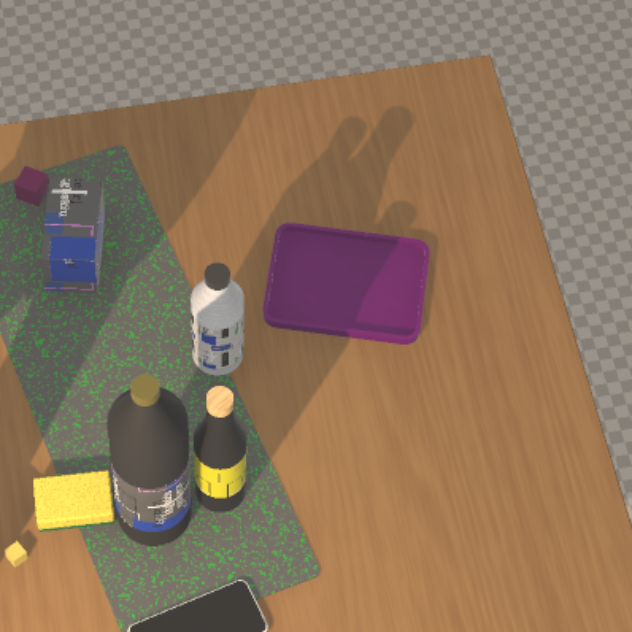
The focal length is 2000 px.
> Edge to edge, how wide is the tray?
0.2 metres.
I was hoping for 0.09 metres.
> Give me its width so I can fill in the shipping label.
0.2 metres.
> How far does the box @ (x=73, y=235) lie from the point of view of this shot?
2.46 metres.
